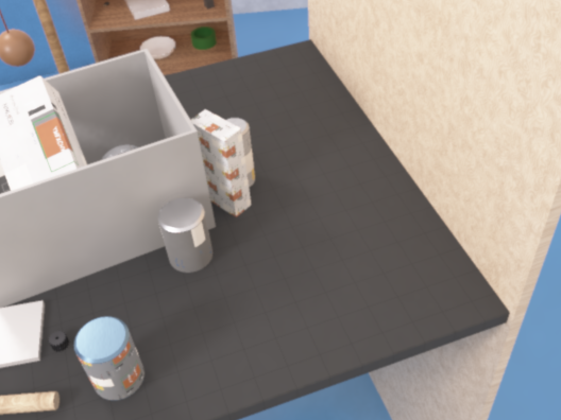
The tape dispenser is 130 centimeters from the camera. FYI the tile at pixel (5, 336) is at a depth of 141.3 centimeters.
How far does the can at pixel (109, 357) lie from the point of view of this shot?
about 120.8 centimeters
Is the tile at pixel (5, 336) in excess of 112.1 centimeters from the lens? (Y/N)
Y
